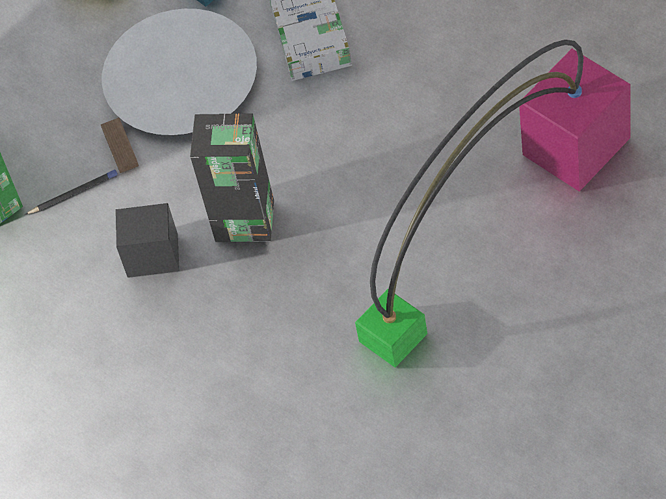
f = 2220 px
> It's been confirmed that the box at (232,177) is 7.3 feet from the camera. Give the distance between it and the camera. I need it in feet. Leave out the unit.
7.3
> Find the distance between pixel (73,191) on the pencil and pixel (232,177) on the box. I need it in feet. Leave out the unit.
0.8
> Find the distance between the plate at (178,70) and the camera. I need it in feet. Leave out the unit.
8.1
